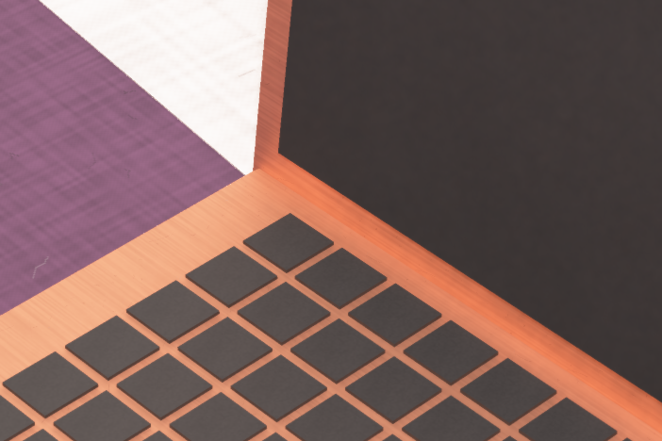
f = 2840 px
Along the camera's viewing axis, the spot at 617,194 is 63.7 cm out.
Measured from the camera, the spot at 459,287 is 68.9 cm away.
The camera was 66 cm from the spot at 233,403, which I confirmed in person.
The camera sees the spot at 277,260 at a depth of 70 cm.
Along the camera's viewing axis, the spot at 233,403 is 66 cm out.
